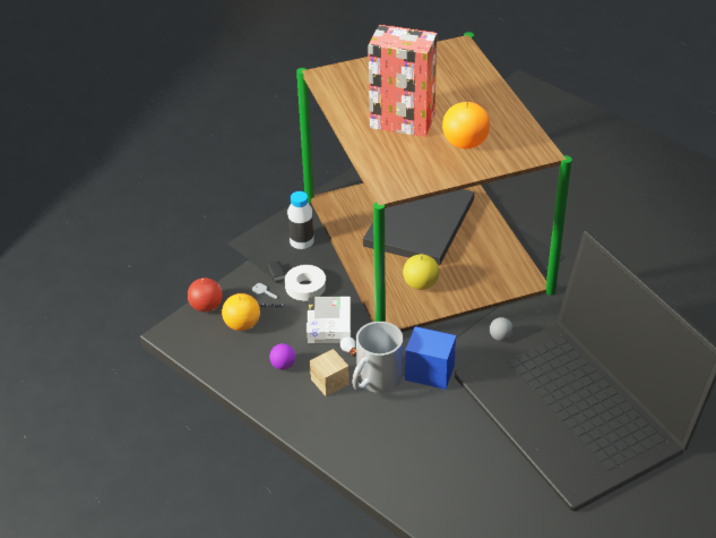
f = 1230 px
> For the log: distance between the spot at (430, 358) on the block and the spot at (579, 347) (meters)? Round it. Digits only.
0.3
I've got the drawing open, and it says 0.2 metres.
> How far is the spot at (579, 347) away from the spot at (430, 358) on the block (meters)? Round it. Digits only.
0.2
